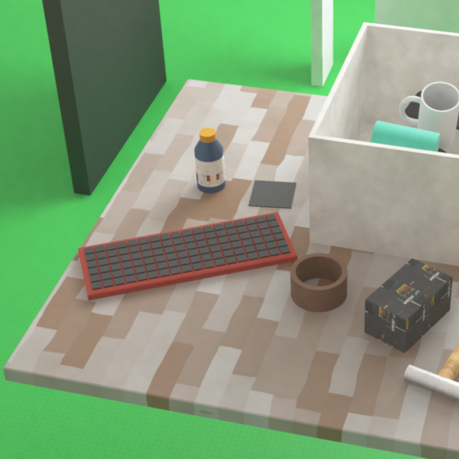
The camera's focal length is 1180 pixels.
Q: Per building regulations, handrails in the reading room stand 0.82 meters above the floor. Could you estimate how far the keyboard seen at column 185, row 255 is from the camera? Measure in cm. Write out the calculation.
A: True size ≈ 35.6 cm
Edge pixels: (83, 274), (288, 235)
Size in pixels = √((288 − 83)² + (274 − 235)²) = 209 px
Depth = focal length × true size / size in pixels = 1180 × 35.6 / 209 = 201.0 cm
